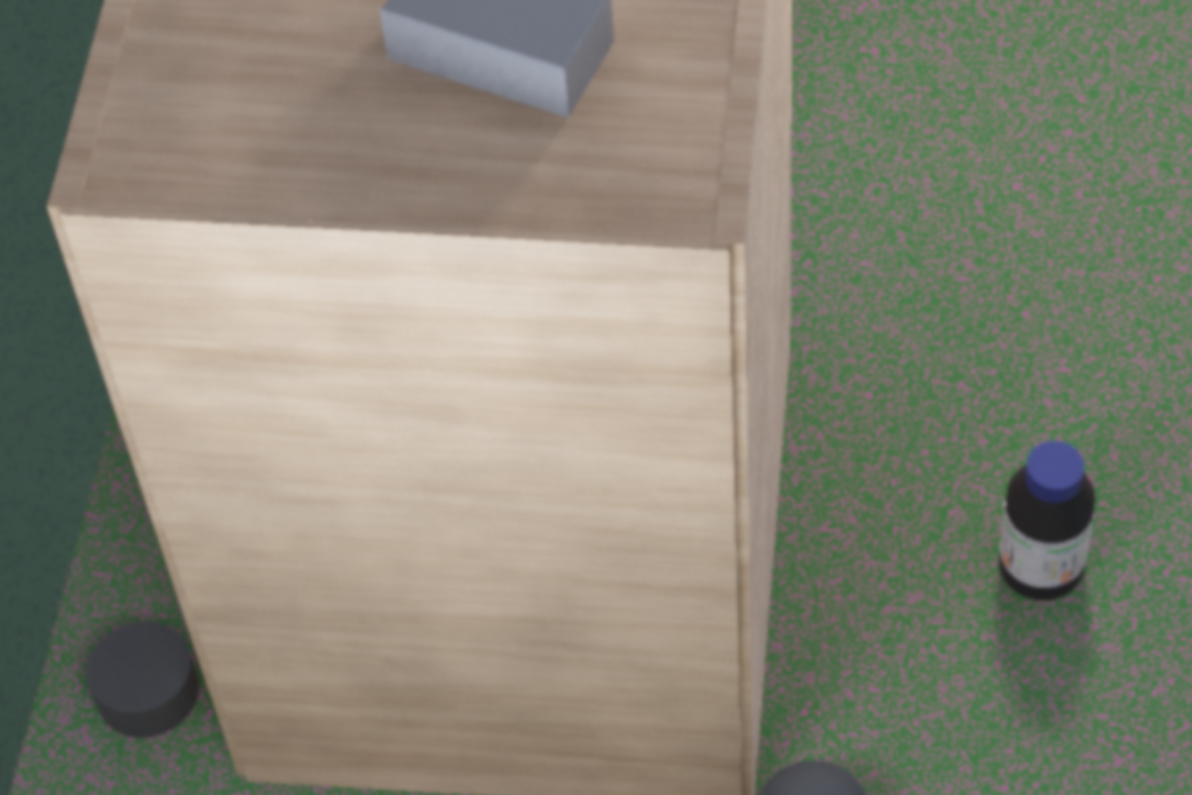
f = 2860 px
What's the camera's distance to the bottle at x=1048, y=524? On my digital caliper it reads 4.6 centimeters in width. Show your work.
Actual size = 4.6 cm (given)
Endpoints: (1005, 514), (1089, 526)
Apparent size = √((1089 − 1005)² + (526 − 514)²) = 85 px
Depth = focal length × actual size / apparent size = 2860 × 4.6 / 85 = 154.8 cm
